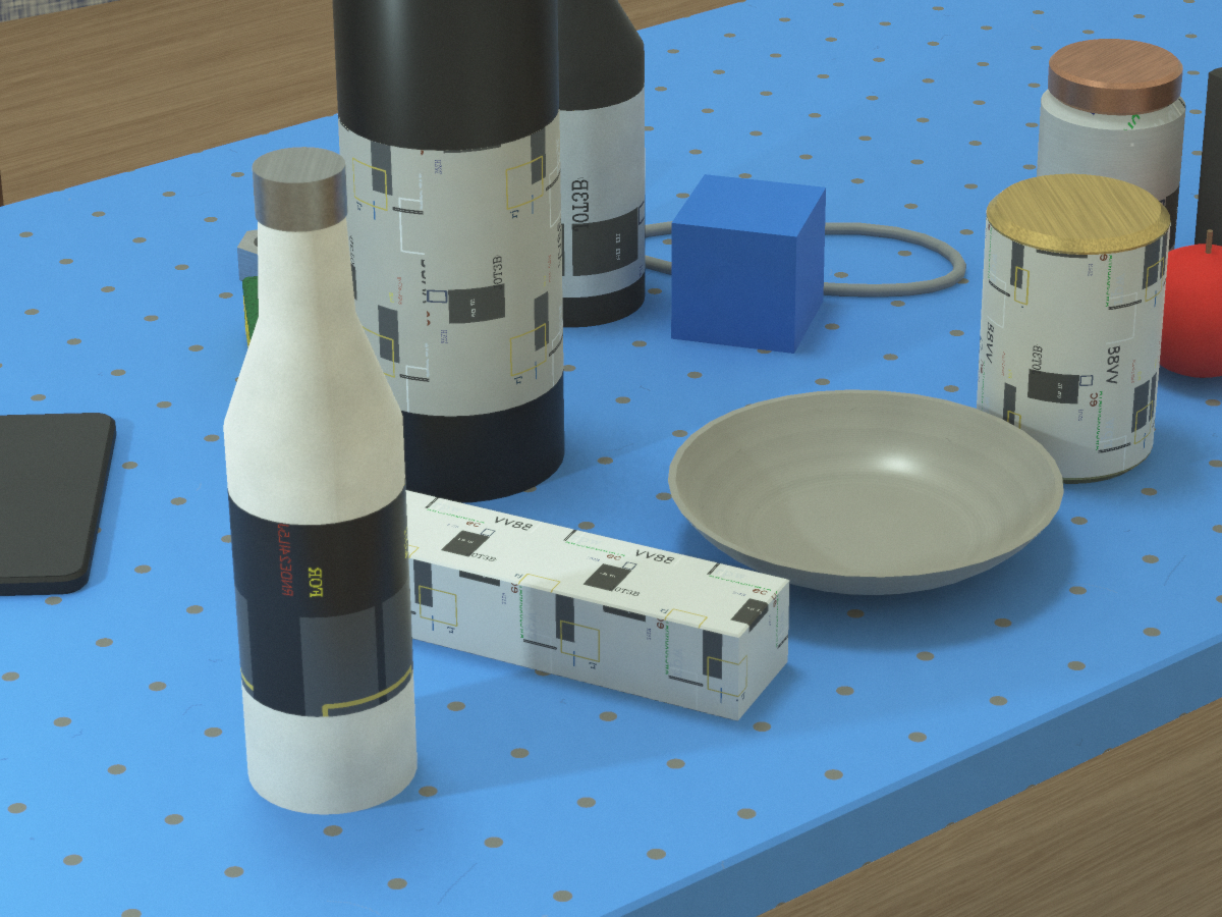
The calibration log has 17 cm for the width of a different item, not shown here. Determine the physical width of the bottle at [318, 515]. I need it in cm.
About 6 cm.
